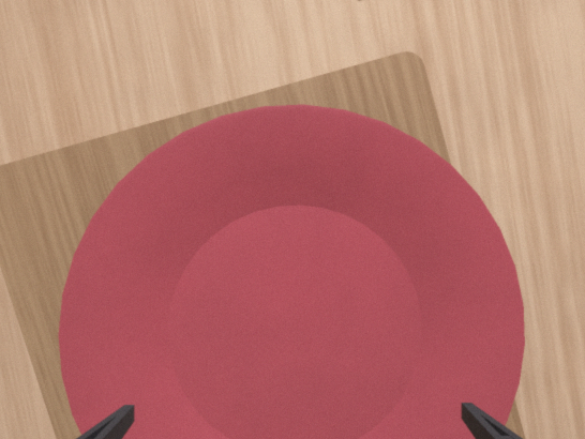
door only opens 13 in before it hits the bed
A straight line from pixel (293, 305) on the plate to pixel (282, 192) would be 2.6 in long.
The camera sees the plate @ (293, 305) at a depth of 10 in.
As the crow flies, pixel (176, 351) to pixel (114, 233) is 3 in.
